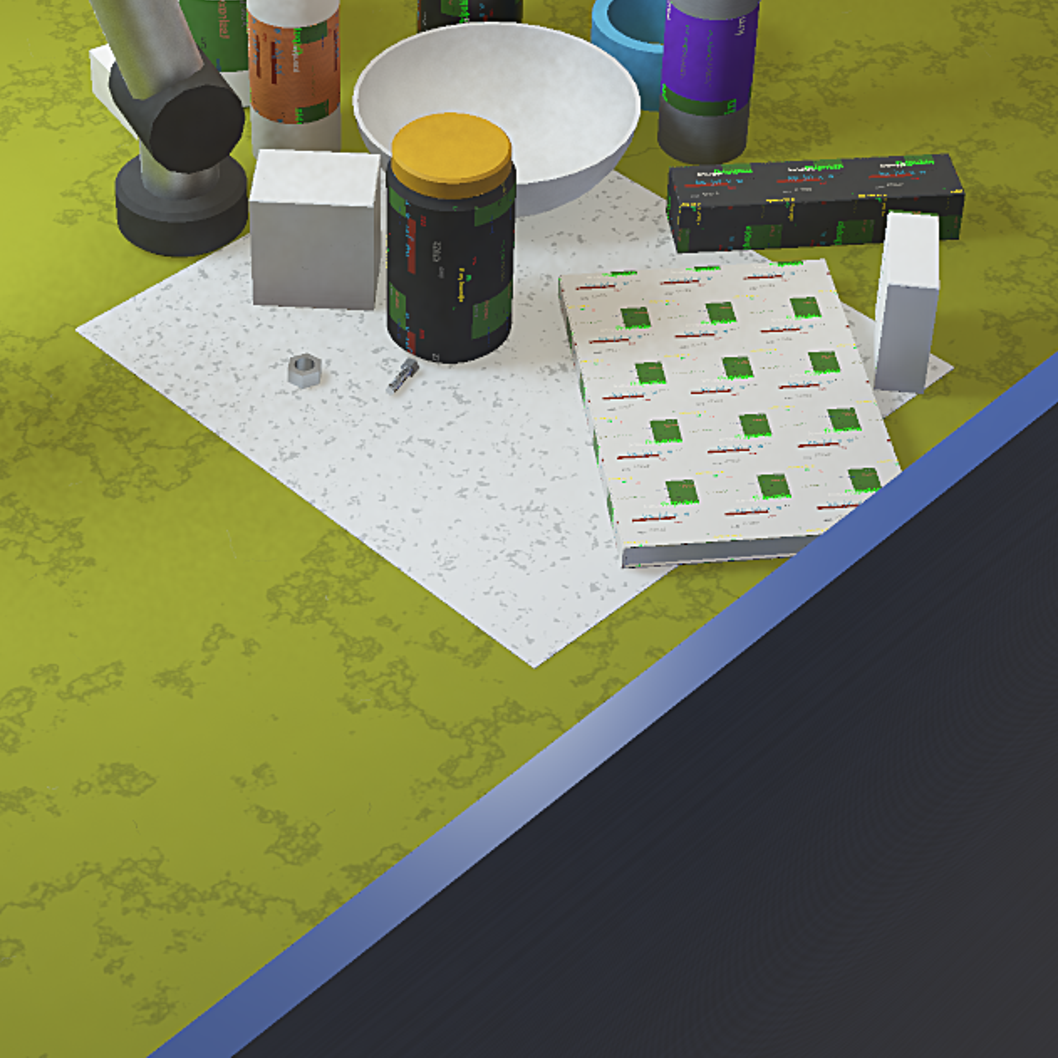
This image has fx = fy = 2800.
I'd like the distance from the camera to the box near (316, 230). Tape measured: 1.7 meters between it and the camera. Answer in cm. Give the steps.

Depth ≈ 170.0 cm (given)
No estimate is needed, so the answer is 170.0 cm.
